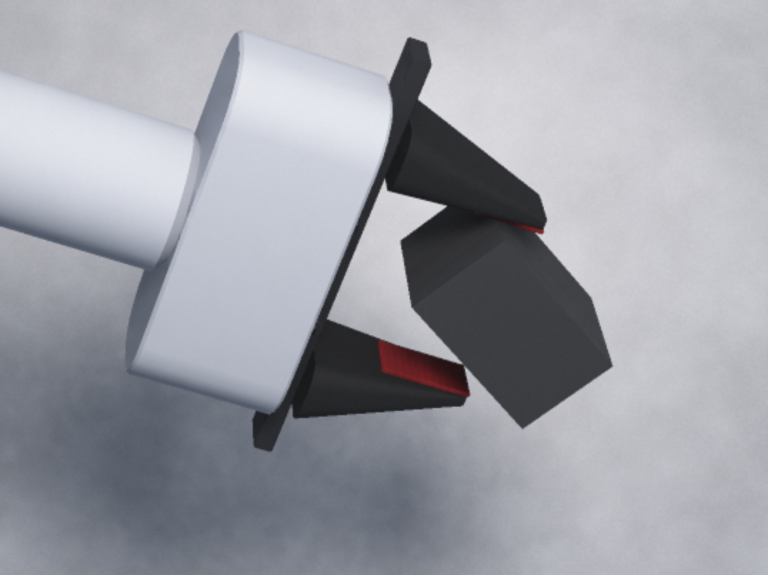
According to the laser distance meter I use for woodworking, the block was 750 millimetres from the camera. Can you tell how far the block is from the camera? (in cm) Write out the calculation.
Depth = 75.0 cm (from the question)
There's nothing to calculate: the depth is 75.0 cm.
